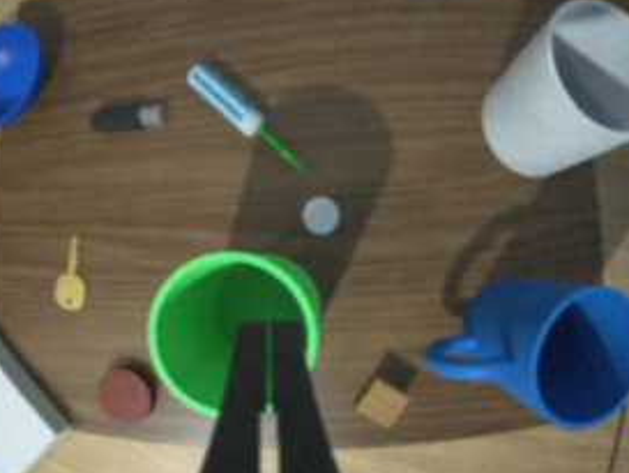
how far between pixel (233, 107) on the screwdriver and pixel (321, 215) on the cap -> about 8.9 centimetres
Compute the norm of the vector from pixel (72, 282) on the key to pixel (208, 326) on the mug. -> about 11.1 centimetres
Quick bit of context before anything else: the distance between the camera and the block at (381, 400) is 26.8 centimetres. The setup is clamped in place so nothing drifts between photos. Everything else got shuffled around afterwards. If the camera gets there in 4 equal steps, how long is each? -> 6.7 centimetres
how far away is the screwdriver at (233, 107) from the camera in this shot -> about 28.2 centimetres
